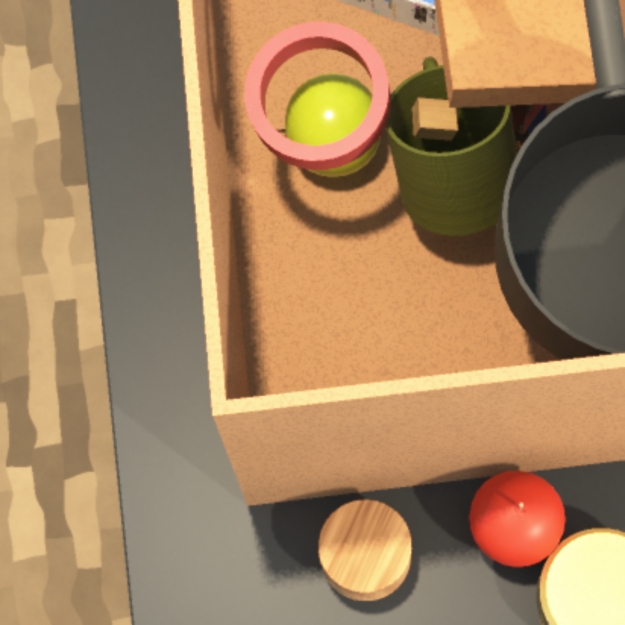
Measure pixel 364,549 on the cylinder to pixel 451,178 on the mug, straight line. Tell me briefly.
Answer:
Roughly 0.254 m in a straight line.
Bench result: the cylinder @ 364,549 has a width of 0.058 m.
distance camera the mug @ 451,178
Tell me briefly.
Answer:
Depth: 0.984 m.
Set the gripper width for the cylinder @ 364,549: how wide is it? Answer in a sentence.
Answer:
It's 0.058 m.
